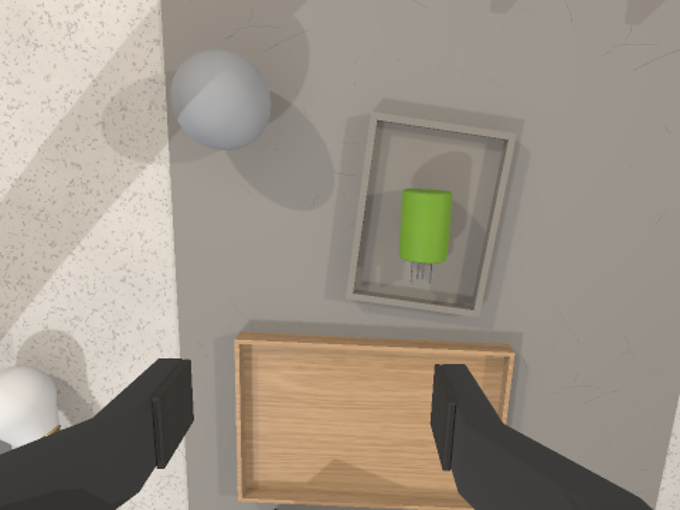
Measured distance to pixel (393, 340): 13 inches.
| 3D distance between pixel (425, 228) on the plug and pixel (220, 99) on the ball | 5.4 inches |
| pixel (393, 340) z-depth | 13 inches |
